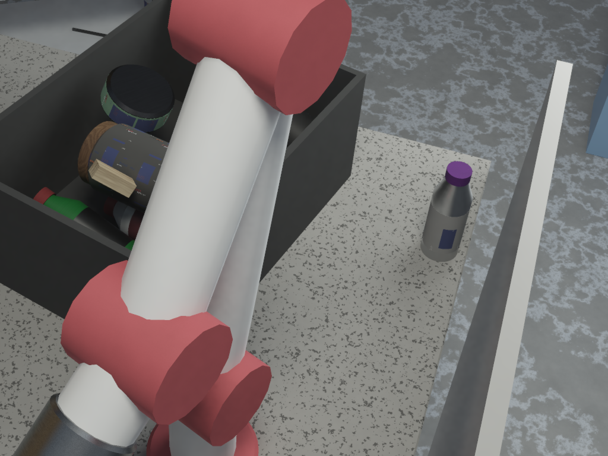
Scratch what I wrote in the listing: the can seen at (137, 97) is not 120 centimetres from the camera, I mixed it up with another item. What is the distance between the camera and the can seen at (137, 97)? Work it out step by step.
Physical span ≈ 8.3 cm
Edges: (104, 86), (171, 108)
Span in pixels = √((171 - 104)² + (108 - 86)²) = 71 px
Focal length ≈ 960 px
Distance from the camera = focal length · physical span / span in pixels = 960 · 8.3 / 71 = 112.2 cm
